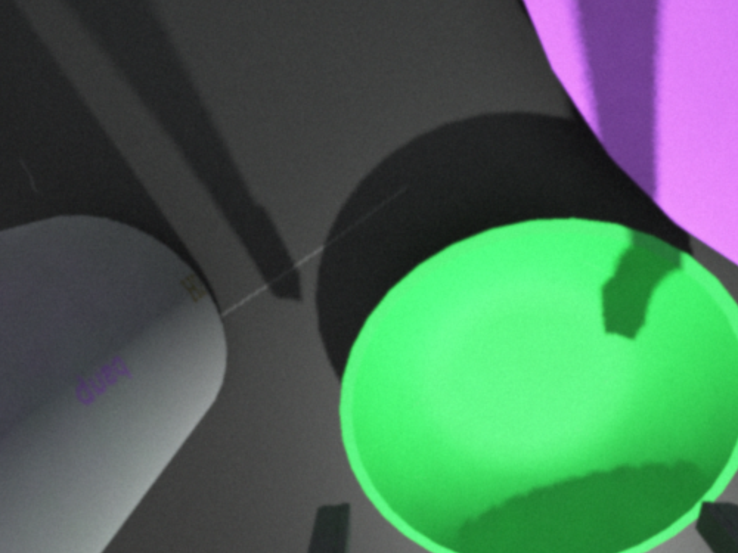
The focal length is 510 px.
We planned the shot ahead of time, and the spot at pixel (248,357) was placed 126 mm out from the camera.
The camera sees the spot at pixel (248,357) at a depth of 126 mm.
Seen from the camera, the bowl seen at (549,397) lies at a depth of 117 mm.
